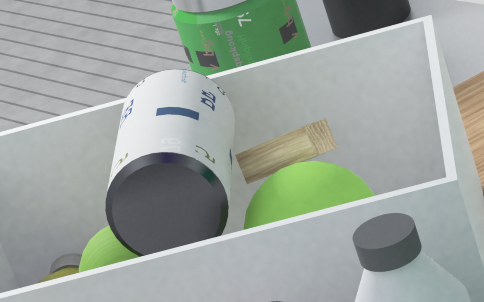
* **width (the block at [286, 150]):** 0.7 in
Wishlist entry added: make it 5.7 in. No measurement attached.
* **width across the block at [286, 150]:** 0.7 in
